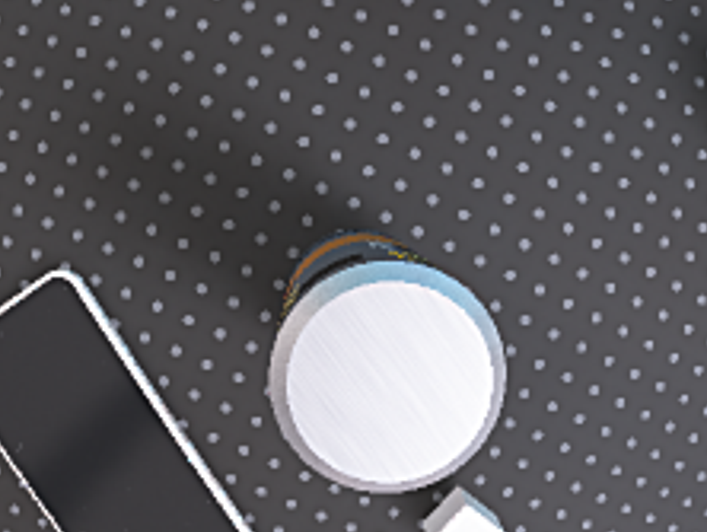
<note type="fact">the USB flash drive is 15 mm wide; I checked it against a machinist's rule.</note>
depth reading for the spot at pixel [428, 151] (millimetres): 304
